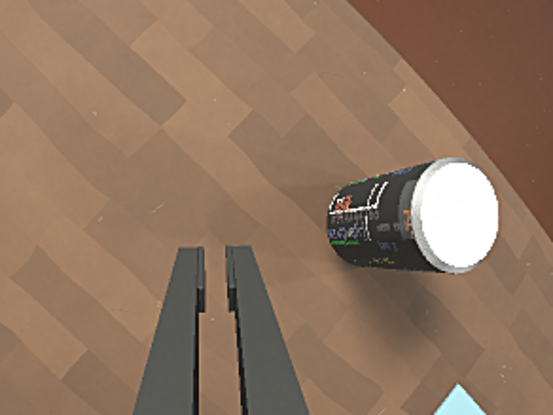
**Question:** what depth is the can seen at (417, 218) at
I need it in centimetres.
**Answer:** 25.8

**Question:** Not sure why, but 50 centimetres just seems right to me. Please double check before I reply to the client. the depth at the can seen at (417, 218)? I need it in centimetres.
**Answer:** 25.8

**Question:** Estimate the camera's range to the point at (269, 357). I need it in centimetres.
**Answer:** 8.5

